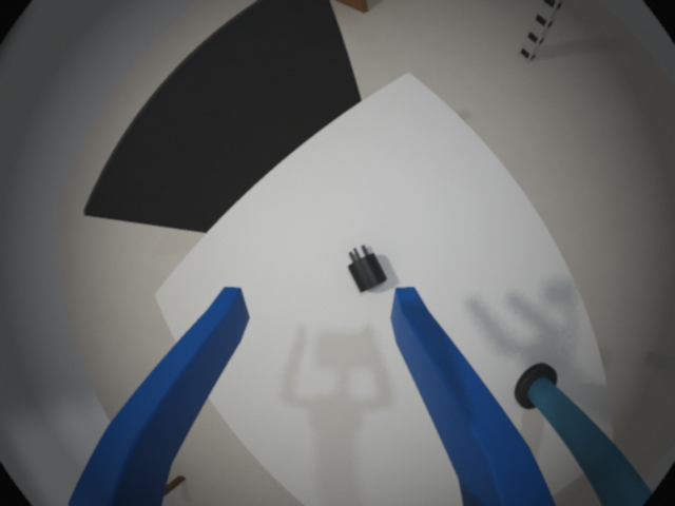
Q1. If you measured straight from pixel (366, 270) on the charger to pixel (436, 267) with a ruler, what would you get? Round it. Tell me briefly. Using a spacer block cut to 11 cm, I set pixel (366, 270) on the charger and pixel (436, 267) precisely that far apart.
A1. Straight line: 11 cm.

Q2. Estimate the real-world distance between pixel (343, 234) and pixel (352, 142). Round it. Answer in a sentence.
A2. It comes to 16 cm.

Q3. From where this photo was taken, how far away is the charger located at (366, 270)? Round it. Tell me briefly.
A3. 33 cm from the camera.

